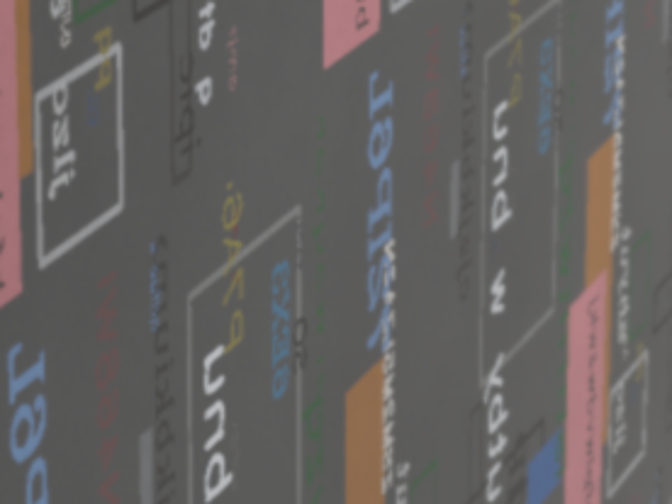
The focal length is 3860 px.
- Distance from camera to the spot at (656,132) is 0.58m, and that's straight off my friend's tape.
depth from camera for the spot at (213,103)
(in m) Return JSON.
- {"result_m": 0.405}
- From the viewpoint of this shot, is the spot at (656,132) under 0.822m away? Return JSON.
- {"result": true}
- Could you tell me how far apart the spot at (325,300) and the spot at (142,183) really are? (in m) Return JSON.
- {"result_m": 0.061}
